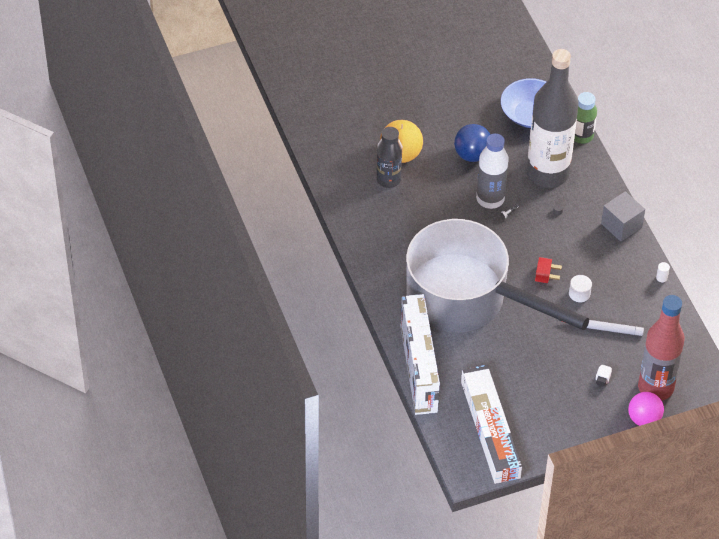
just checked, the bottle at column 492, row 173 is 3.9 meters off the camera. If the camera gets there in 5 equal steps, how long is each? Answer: 0.78 meters
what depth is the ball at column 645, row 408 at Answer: roughly 3.67 meters
